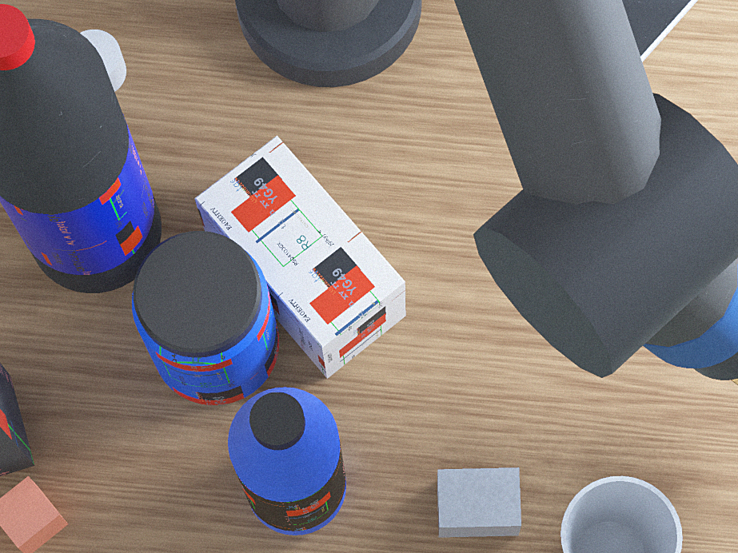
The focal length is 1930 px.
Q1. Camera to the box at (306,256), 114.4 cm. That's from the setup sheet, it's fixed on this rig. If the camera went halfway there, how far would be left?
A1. 57.2 cm.

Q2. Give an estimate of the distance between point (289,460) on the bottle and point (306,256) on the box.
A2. About 15.9 cm.

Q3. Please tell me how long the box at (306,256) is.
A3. About 13.6 cm.

